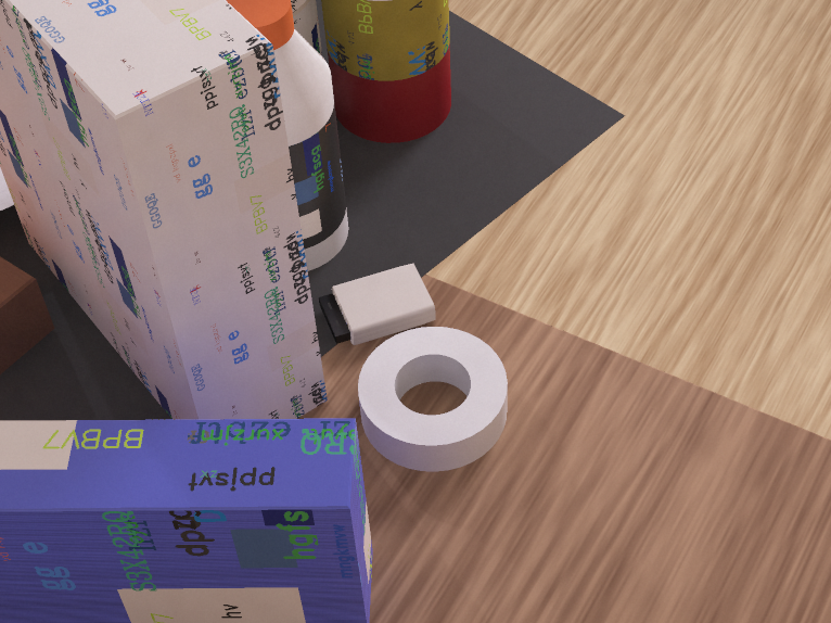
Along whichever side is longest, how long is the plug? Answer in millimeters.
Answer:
46 mm
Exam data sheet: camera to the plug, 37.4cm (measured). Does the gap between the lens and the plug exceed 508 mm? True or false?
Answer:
false
